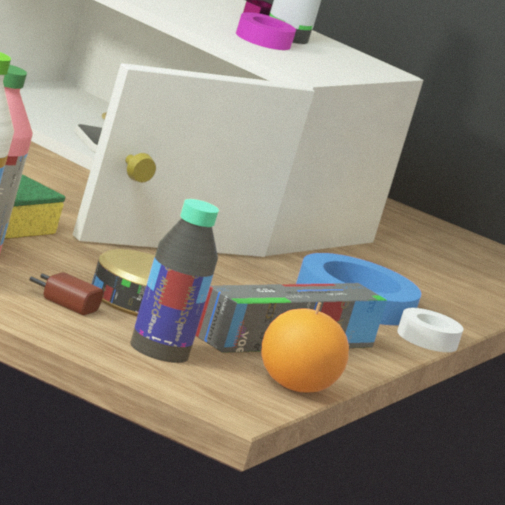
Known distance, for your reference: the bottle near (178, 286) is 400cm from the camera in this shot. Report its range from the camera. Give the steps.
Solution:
Distance ≈ 400.0 cm, as given
Answer: 400.0 cm
